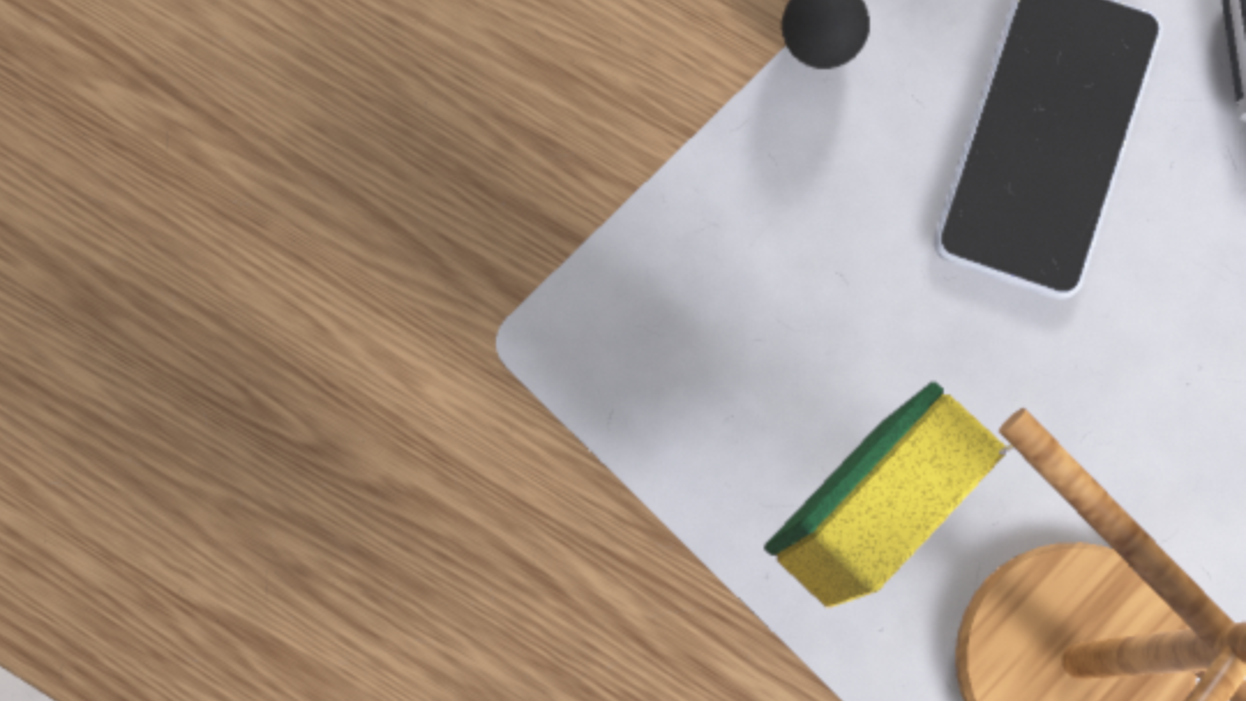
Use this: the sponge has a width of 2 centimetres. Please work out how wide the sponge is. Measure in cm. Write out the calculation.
True size ≈ 2.0 cm (as stated)
No estimate is needed, so the answer is 2.0 cm.
